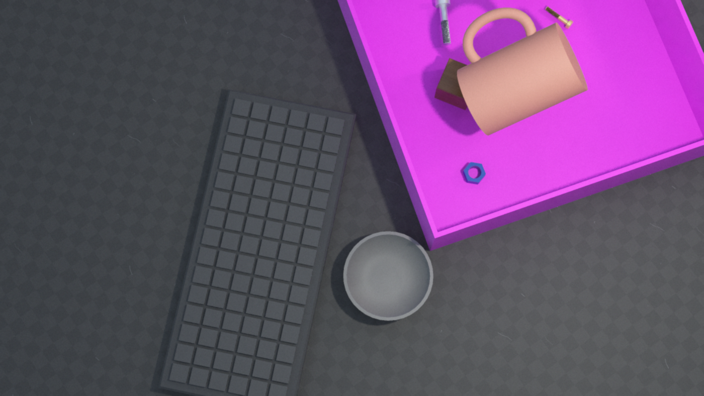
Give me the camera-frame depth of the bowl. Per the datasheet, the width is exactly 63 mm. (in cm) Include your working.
Actual size ≈ 6.3 cm (given)
Opposite edges: (356, 244), (419, 307)
Size in the image = √((419 - 356)² + (307 - 244)²) = 89 px
Focal length ≈ 1110 px
Depth = focal length × actual size / size in the image = 1110 × 6.3 / 89 = 78.6 cm
